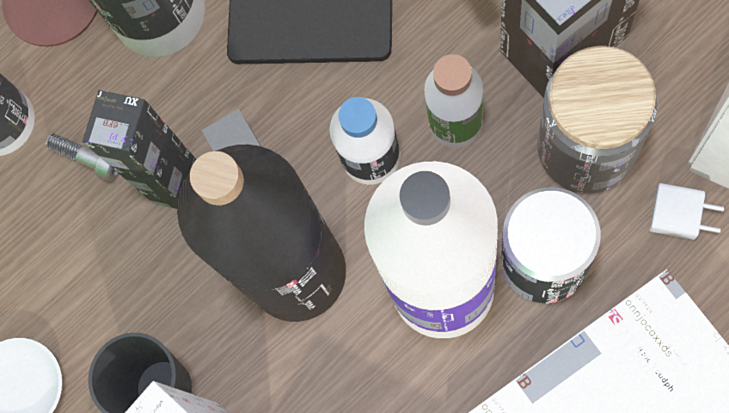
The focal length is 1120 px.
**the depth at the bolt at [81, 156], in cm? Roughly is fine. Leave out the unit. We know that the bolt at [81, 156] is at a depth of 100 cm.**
100

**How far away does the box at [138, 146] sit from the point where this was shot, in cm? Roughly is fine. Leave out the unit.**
84

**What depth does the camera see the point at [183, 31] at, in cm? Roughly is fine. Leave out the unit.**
101

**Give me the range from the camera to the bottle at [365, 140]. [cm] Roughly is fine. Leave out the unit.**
90

